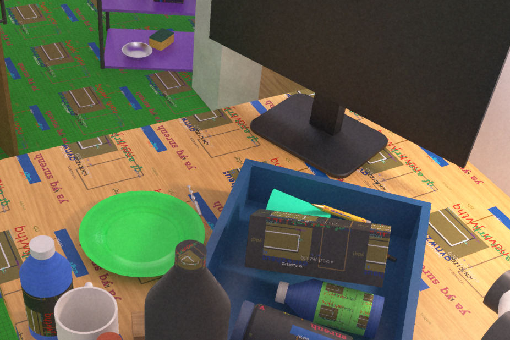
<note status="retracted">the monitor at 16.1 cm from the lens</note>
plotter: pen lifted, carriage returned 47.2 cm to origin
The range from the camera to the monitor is 121.9 cm.
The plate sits 115.1 cm from the camera.
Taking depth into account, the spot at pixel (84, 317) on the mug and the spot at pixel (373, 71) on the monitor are 62.7 cm apart.
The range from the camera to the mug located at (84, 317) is 96.1 cm.
